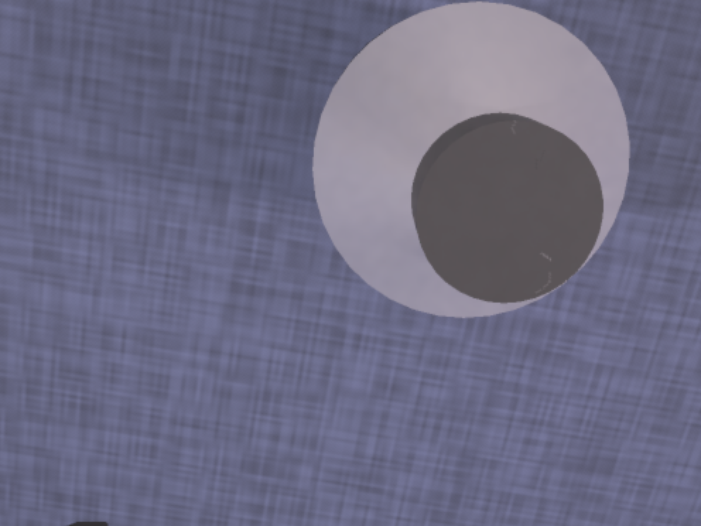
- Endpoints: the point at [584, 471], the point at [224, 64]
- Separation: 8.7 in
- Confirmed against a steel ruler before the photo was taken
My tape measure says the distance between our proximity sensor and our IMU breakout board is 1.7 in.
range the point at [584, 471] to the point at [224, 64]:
8.7 in
